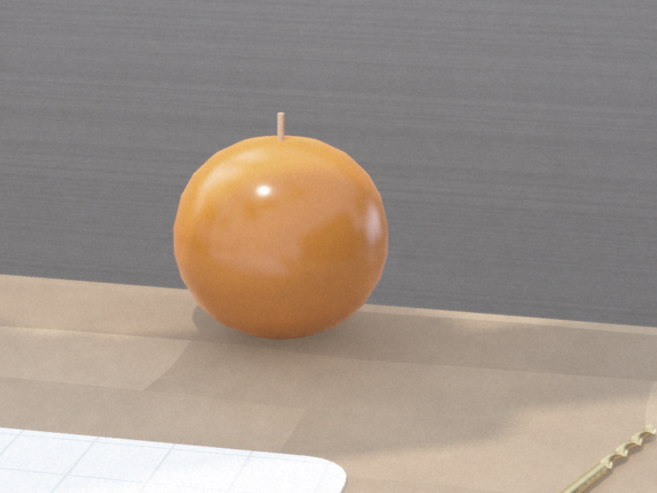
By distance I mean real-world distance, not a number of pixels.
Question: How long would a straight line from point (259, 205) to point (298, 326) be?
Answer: approximately 1.9in

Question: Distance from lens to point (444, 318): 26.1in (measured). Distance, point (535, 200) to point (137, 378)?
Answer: approximately 11.3in

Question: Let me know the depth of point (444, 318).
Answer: 26.1in

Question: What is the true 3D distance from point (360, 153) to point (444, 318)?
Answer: approximately 7.4in

